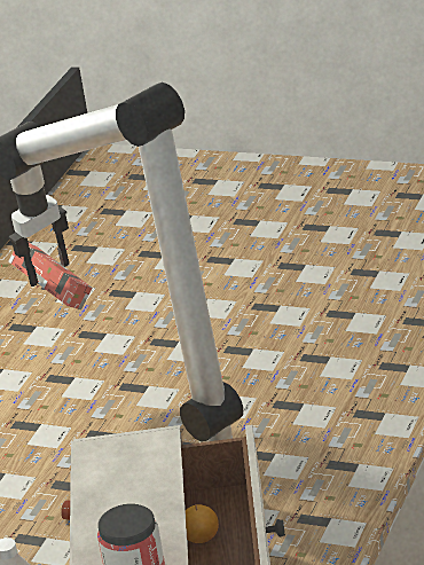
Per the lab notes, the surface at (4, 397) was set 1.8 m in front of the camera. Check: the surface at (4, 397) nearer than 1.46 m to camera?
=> No.
